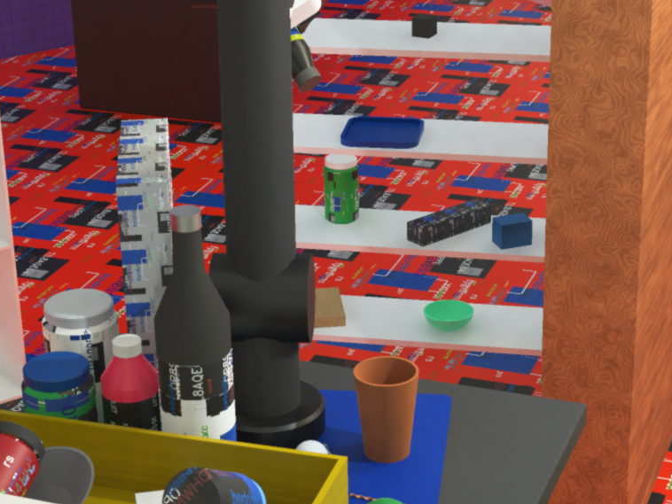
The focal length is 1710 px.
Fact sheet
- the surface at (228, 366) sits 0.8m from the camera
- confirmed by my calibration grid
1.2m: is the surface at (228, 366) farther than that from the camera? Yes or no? no
